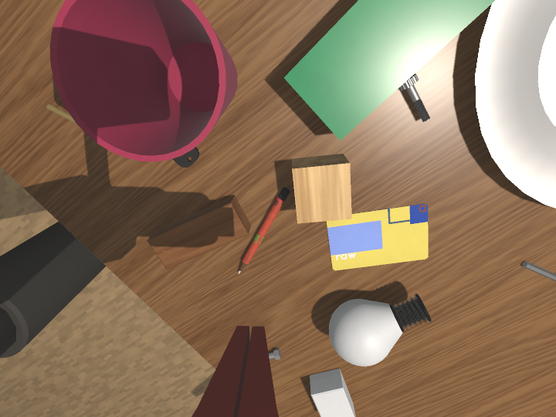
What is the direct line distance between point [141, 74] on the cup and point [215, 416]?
Point [141, 74] on the cup and point [215, 416] are 8 inches apart.
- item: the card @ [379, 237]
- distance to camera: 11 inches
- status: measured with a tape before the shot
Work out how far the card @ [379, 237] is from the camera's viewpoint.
Relative to the camera, the card @ [379, 237] sits at a depth of 11 inches.
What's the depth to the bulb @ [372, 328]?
The camera is separated from the bulb @ [372, 328] by 10 inches.
